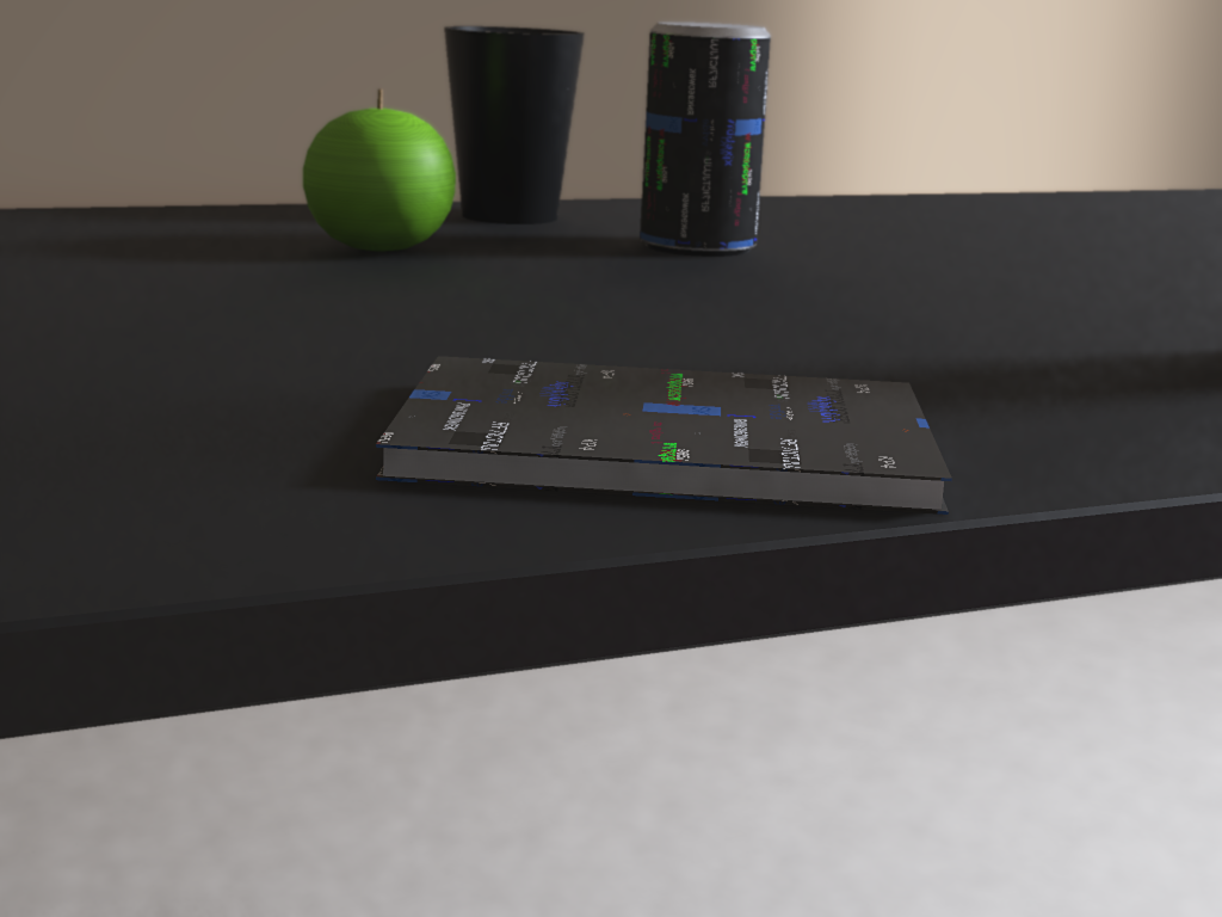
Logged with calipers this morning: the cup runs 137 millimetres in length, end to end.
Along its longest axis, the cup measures 137 millimetres.
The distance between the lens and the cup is 1176 millimetres.
